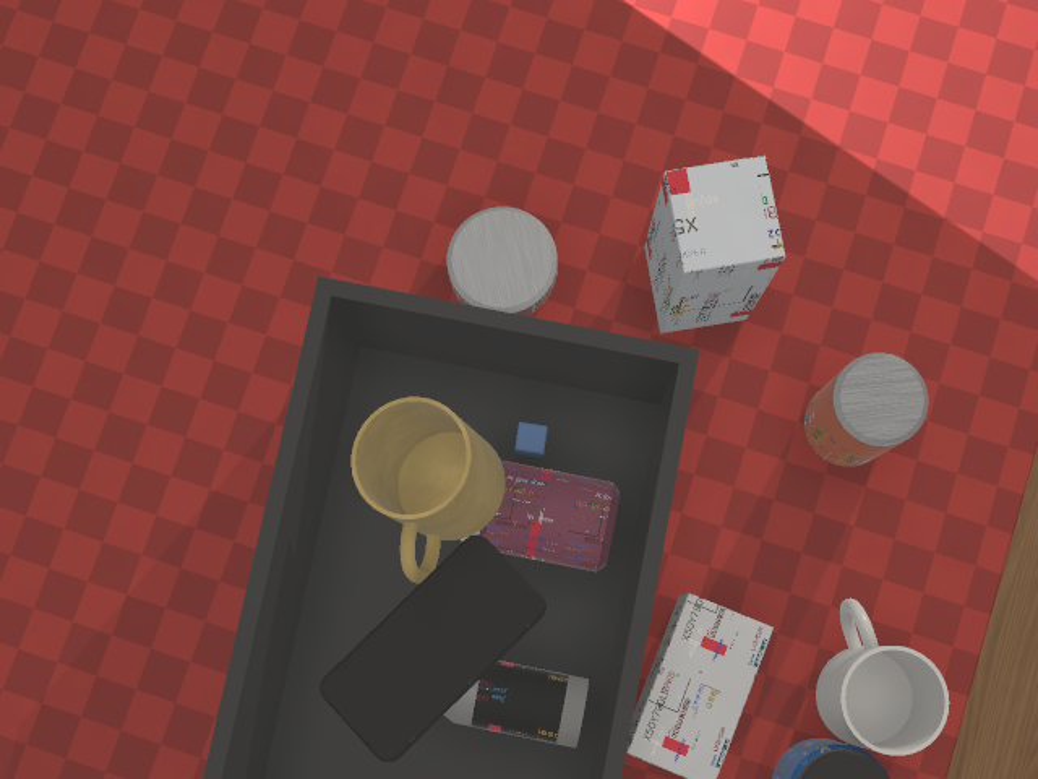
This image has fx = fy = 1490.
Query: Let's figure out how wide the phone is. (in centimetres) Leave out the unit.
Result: 7.2
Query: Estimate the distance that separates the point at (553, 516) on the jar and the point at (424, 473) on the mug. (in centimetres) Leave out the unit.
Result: 10
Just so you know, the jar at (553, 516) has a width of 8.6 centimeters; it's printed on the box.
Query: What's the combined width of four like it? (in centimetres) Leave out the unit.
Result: 34.4
